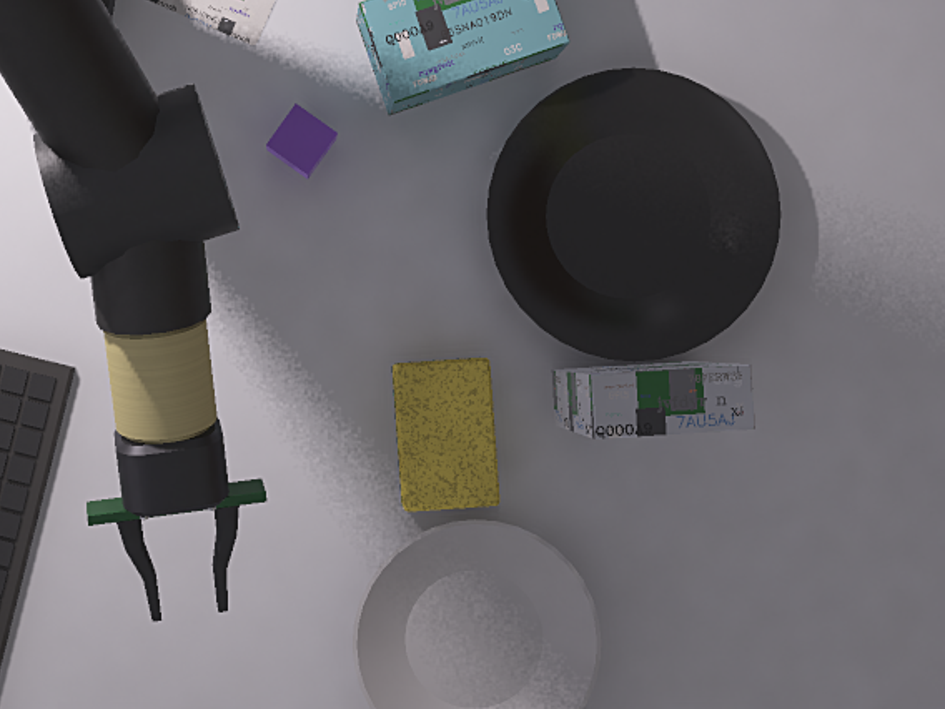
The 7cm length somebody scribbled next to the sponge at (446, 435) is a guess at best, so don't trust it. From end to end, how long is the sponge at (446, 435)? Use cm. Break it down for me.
Distance ≈ 121.8 cm
Edges: (440, 360), (451, 507)
Size in the image = √((451 − 440)² + (507 − 360)²) = 147 px
Focal length ≈ 1850 px
Actual size = distance × size in the image ÷ focal length = 121.8 × 147 ÷ 1850 = 9.7 cm
